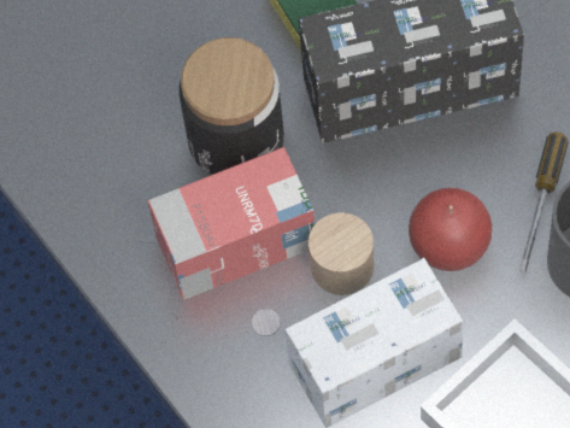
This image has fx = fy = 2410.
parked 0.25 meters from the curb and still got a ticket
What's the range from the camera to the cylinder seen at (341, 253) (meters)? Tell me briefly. Its depth is about 1.92 meters.
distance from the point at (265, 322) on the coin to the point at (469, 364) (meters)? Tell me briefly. ~0.17 meters
